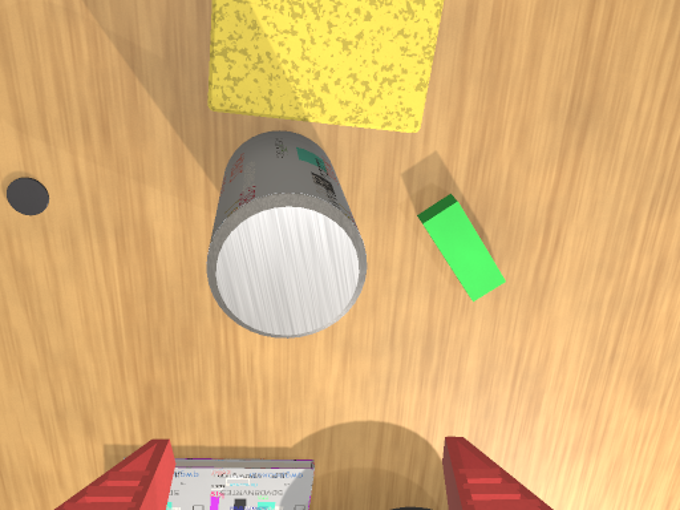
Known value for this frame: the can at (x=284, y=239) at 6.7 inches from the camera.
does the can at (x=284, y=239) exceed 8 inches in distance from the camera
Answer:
no
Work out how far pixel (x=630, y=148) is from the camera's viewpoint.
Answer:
10.6 inches
